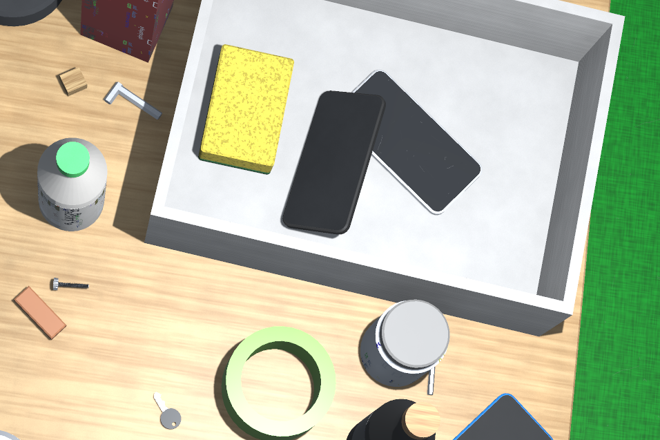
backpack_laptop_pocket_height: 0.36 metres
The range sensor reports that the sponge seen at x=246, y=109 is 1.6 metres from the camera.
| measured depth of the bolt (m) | 1.58 |
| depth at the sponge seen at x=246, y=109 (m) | 1.6 |
